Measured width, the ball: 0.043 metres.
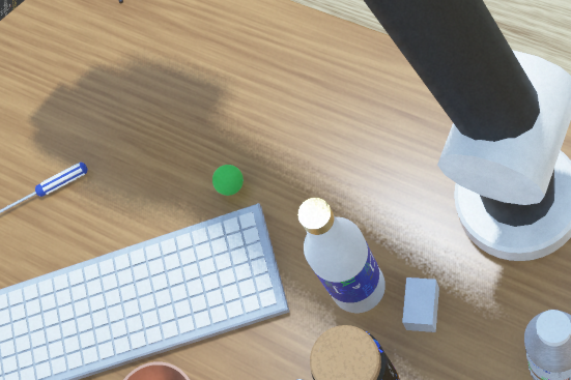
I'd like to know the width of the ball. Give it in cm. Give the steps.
Real span = 4.3 cm (as stated)
There's nothing to calculate: the width is 4.3 cm.
